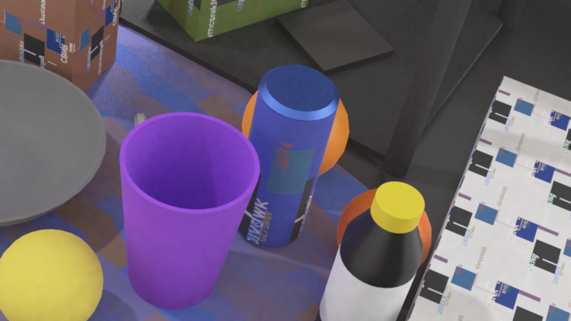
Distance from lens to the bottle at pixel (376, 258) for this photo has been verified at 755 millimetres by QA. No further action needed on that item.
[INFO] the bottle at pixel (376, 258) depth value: 755 millimetres.
